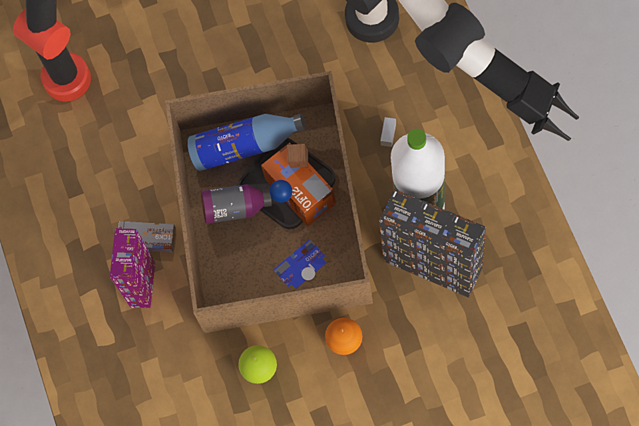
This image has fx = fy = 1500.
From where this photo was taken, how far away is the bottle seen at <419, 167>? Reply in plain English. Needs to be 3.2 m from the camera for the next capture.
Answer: Along the camera's viewing axis, the bottle seen at <419, 167> is 2.43 m out.
